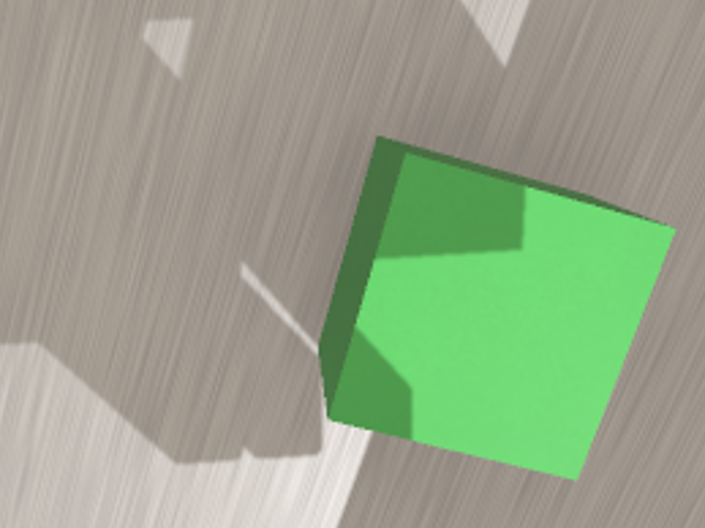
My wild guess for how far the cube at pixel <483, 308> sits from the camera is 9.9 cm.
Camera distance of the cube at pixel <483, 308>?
I'd say 11.1 cm.
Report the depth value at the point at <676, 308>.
14.8 cm.
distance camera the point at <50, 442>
About 14.4 cm.
